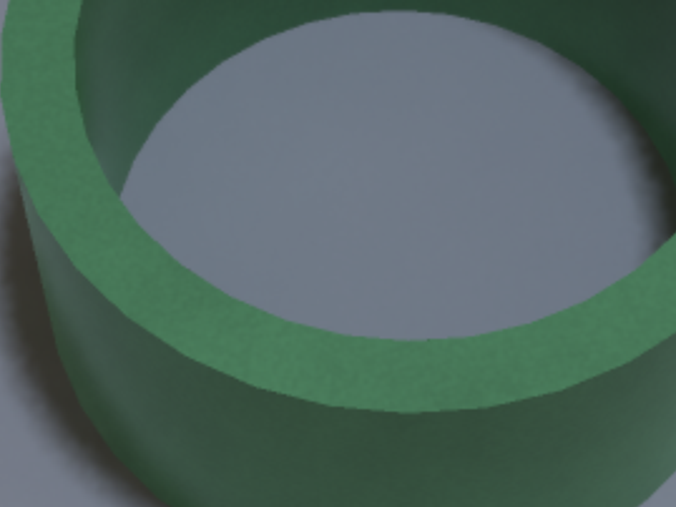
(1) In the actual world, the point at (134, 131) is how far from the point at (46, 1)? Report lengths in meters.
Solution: 0.044 m
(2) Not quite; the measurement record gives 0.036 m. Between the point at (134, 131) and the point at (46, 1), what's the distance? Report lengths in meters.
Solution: 0.036 m
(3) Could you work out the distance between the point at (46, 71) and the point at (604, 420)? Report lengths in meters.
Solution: 0.061 m
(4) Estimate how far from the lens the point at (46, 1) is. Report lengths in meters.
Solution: 0.226 m
